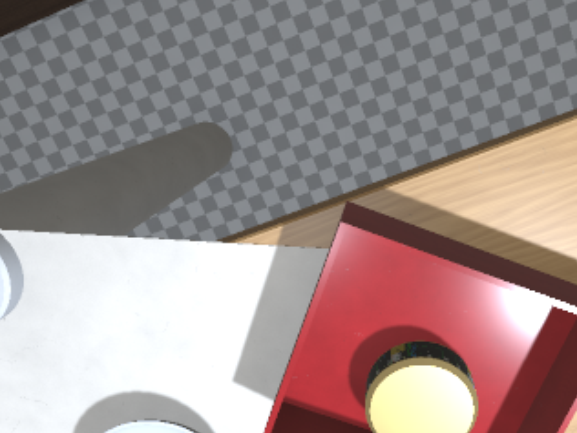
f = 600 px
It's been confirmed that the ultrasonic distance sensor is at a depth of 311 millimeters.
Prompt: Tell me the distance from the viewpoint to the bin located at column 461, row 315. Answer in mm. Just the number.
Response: 442

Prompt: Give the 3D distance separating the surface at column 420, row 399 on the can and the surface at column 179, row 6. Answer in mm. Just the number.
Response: 857

